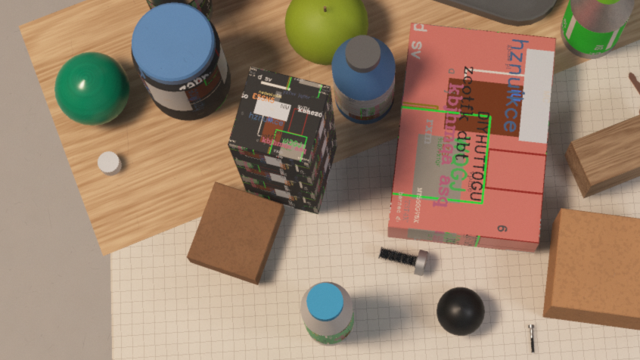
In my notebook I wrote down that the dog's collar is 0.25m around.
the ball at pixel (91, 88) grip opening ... 0.07m
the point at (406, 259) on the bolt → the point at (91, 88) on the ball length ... 0.32m
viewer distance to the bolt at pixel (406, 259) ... 1.36m
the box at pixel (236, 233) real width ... 0.07m
